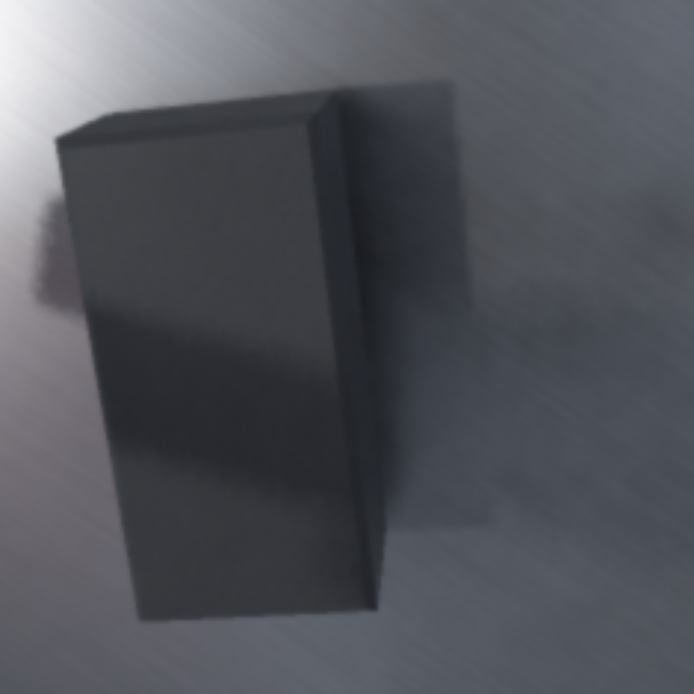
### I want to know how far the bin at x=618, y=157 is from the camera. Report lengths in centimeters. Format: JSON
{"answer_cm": 12.9}

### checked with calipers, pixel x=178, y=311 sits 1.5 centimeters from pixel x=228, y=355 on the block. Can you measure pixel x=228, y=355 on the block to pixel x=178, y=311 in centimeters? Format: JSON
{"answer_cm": 1.5}

